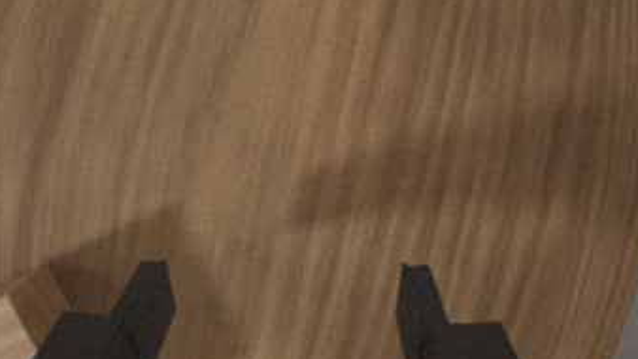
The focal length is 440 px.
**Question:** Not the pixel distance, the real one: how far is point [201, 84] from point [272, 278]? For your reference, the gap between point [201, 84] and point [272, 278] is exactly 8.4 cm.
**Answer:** No need to estimate: it's 8.4 cm.

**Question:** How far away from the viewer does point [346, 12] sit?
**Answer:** 17.6 cm from the camera.

